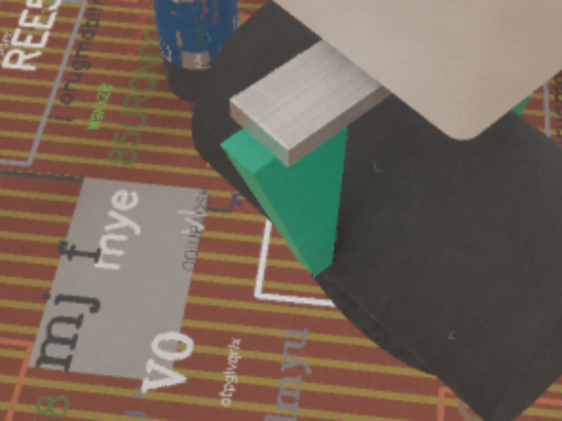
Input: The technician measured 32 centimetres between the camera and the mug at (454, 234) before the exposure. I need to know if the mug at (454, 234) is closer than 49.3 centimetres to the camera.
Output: Yes
